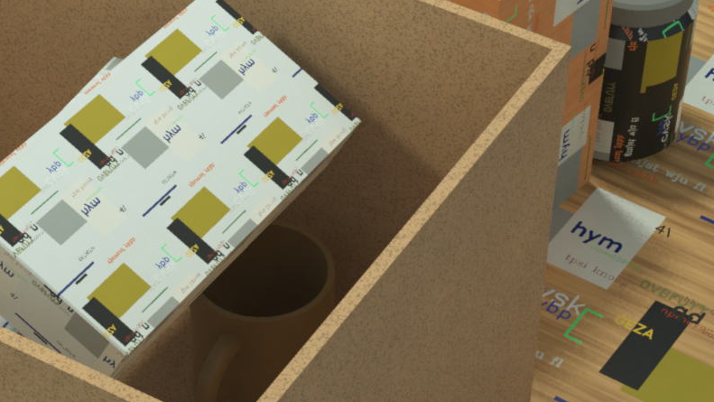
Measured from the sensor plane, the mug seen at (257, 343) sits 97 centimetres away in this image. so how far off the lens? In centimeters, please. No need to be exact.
97 centimetres
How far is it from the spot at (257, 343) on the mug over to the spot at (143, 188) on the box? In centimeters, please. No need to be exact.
around 14 centimetres
